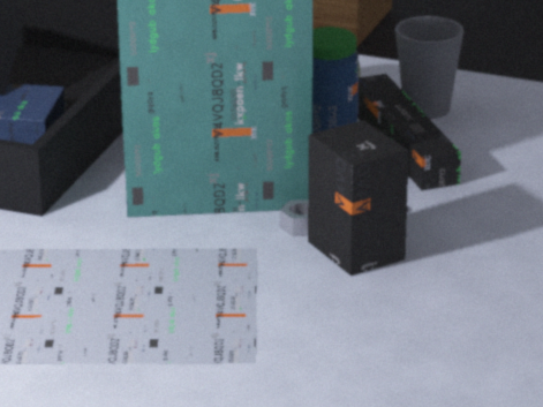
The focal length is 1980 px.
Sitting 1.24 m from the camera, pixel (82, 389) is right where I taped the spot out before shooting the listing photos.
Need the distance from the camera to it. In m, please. 1.24 m
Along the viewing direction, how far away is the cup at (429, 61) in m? around 1.56 m
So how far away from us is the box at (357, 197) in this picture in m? around 1.34 m
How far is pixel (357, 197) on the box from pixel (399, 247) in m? around 0.06 m
